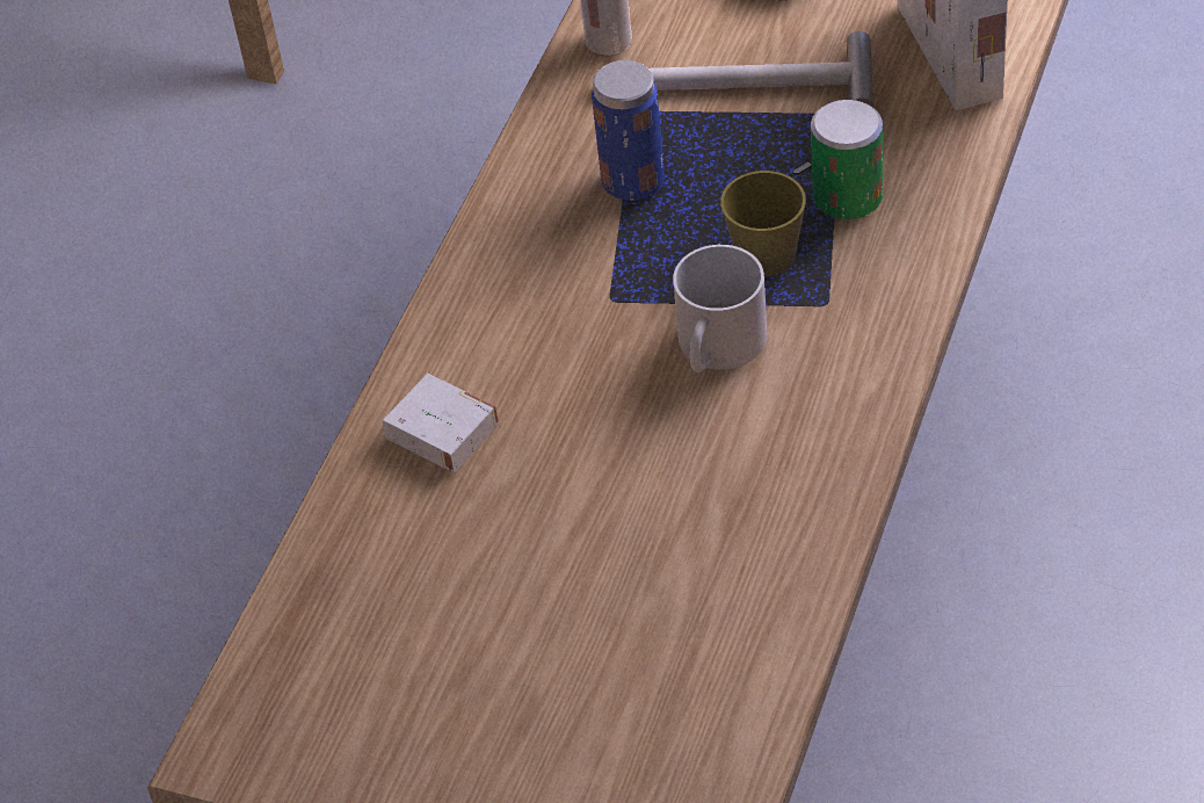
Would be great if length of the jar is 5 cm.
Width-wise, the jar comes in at 6 cm.
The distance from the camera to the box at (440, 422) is 251 cm.
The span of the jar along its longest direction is 15 cm.
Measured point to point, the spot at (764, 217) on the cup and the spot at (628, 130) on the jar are 17 cm apart.
